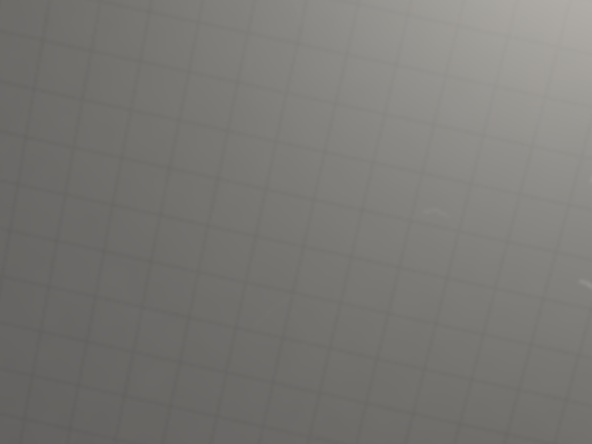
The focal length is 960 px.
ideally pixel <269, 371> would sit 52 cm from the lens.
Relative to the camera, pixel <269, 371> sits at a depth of 36.4 cm.
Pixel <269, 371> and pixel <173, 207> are 7.2 cm apart.
